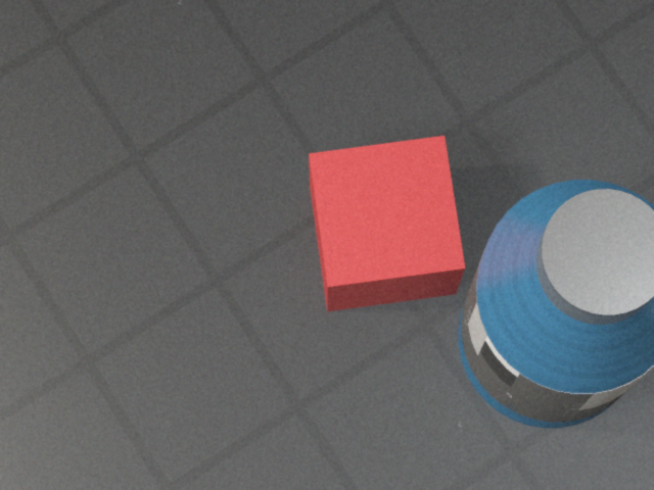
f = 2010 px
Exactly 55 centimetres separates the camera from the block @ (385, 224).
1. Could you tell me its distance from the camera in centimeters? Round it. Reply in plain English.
The block @ (385, 224) sits 55 centimetres from the camera.
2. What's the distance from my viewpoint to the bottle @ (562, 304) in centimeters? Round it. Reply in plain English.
Relative to the camera, the bottle @ (562, 304) sits at a depth of 47 centimetres.
